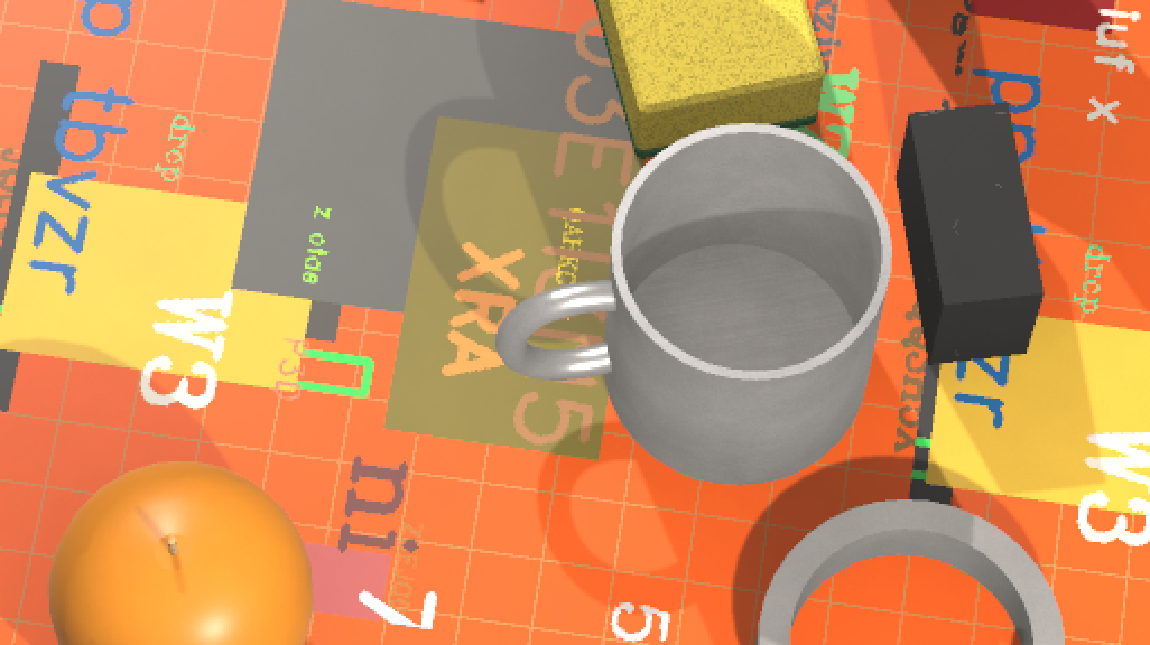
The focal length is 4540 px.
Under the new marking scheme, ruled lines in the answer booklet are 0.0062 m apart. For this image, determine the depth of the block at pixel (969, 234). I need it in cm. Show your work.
Actual span ≈ 8.3 cm
Opposite edges: (947, 111), (991, 358)
Apparent span = √((991 − 947)² + (358 − 111)²) = 251 px
Distance = focal length × actual span / apparent span = 4540 × 8.3 / 251 = 150.1 cm
